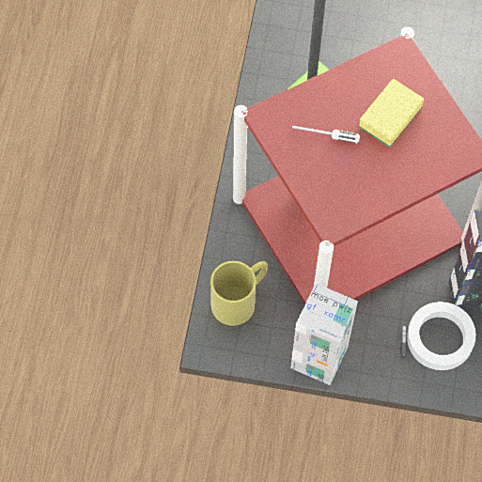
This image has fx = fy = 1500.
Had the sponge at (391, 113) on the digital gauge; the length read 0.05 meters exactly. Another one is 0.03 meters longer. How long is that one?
That comes to 0.08 meters.
